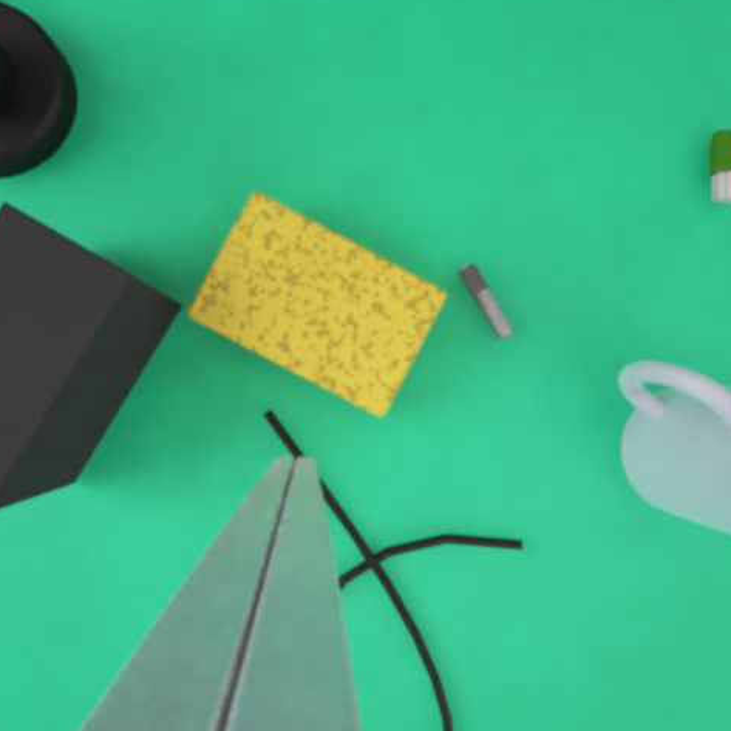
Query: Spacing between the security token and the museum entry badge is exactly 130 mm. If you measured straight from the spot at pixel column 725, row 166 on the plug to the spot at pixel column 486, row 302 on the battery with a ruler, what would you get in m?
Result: 0.159
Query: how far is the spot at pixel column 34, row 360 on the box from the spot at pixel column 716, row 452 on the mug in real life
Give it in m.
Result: 0.284
